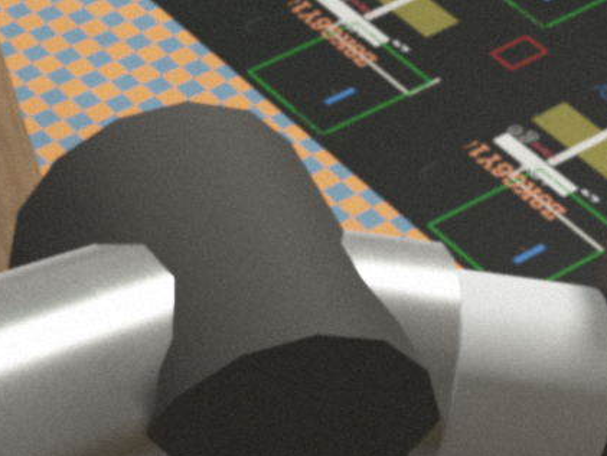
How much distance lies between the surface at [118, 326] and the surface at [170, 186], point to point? They're about 6.5 cm apart.
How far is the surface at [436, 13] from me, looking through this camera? Depth: 240 cm.
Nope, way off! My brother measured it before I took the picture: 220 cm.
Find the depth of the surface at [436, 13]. 220 cm.
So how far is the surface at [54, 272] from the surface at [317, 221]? 8.4 cm
